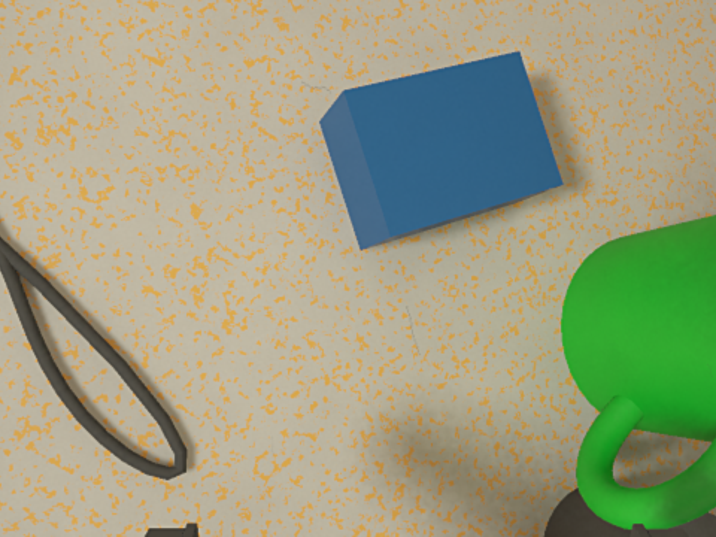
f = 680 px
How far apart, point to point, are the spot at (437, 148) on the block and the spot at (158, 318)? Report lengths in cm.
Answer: Around 9 cm.
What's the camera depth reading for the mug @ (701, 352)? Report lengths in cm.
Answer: Around 16.8 cm.
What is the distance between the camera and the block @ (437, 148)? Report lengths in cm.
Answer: Around 18.8 cm.
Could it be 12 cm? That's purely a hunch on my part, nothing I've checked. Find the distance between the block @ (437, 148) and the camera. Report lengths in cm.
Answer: Around 18.8 cm.
